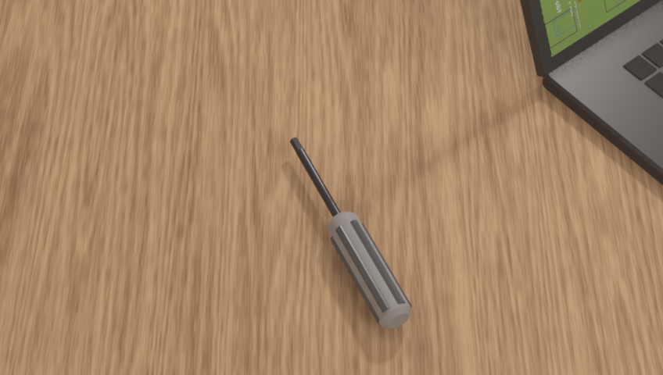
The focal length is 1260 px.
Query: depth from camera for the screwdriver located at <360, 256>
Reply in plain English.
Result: About 0.724 m.
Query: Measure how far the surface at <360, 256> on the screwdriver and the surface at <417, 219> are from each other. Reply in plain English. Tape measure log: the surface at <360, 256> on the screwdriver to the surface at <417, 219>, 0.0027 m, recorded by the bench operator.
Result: About 0.06 m, going by the photo. Is 0.0027 m a typo?
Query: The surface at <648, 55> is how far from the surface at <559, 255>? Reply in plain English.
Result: Around 0.176 m, point to point.
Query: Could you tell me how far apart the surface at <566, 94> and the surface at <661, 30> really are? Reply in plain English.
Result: Close to 0.096 m.
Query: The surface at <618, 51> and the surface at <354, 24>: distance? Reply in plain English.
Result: Roughly 0.18 m in a straight line.
